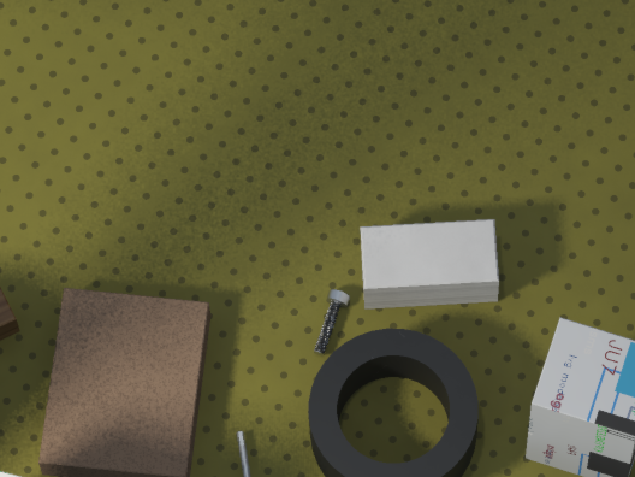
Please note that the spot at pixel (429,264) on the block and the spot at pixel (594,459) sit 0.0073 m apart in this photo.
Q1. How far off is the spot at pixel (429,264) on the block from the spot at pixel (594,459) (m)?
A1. I think there's been a mix-up: it looks like 0.18 m, not 0.0073 m.

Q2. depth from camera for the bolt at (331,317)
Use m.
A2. 2.52 m

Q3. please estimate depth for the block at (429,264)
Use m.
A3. 2.5 m

